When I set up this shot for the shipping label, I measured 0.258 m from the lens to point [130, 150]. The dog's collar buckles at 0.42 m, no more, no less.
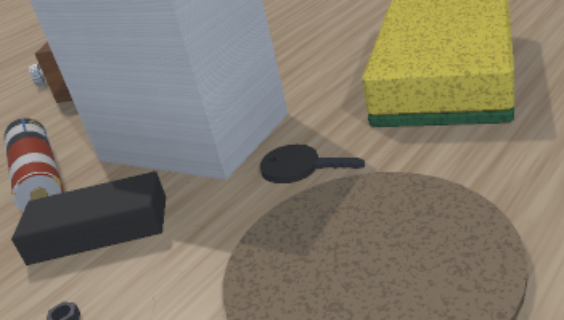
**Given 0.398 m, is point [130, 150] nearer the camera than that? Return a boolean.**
true

